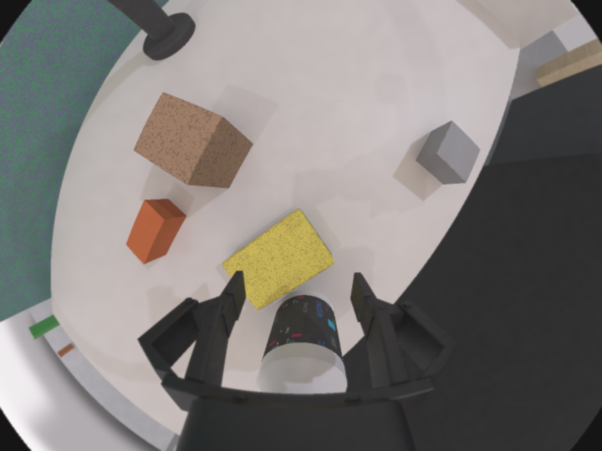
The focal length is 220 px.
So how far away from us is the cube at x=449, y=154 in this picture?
Estimated at 173 millimetres.
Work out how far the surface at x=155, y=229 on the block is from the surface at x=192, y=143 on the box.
About 114 millimetres.
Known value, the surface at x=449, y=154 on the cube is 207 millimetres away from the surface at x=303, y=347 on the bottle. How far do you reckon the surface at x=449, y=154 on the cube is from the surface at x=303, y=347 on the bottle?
Straight line: 207 millimetres.
